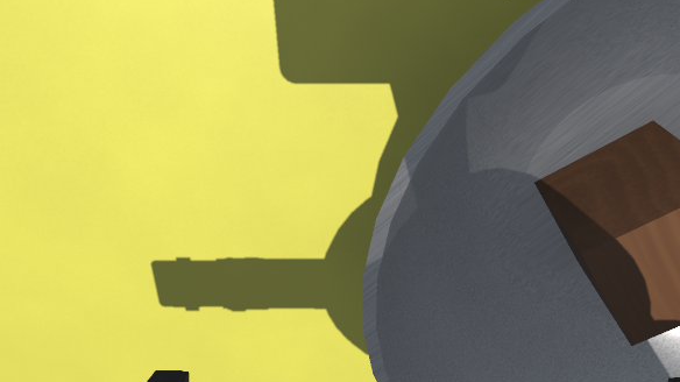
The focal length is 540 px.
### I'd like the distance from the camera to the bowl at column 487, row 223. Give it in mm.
161

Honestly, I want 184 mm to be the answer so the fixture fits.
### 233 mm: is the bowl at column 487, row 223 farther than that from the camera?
Nope

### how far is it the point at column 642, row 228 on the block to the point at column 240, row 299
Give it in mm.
123

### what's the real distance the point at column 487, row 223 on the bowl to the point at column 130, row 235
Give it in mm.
110

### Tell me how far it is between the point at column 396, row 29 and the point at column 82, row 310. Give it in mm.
140

